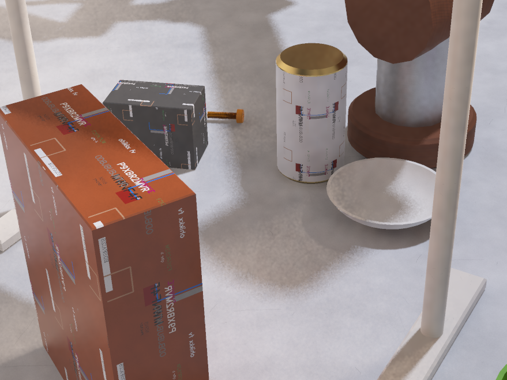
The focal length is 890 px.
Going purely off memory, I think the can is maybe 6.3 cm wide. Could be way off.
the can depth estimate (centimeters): 81.4
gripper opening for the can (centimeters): 6.5
